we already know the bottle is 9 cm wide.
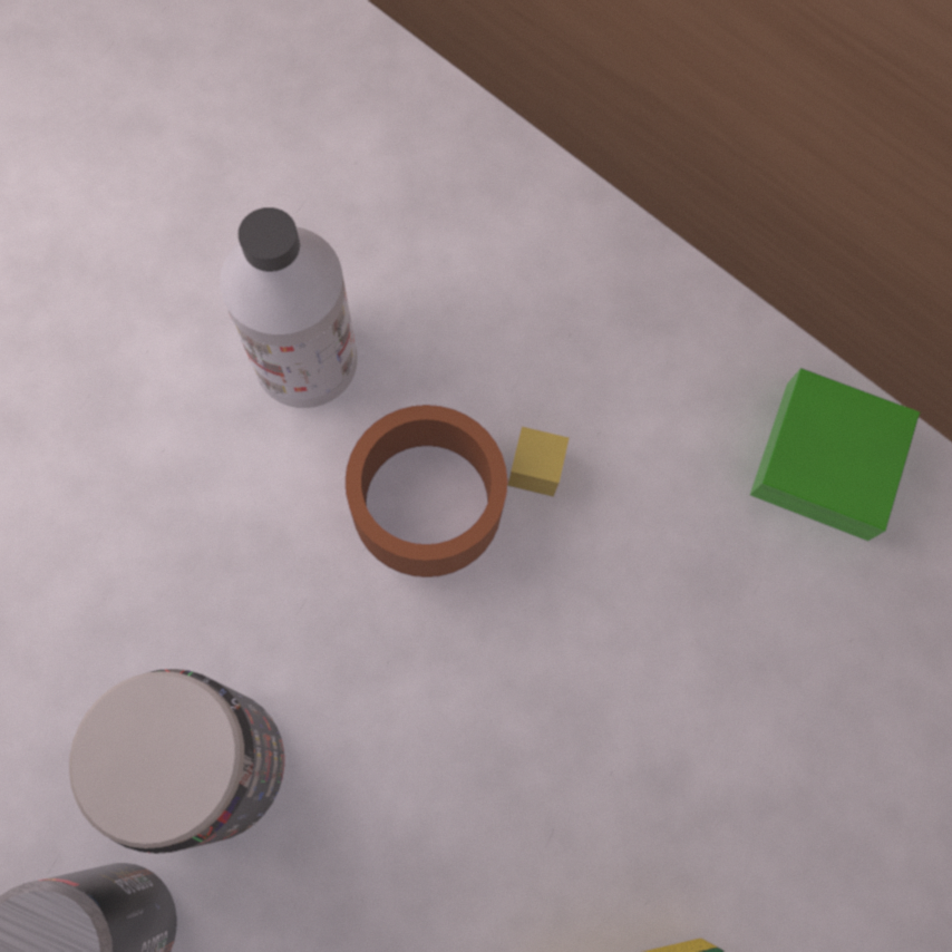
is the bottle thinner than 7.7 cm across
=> No.
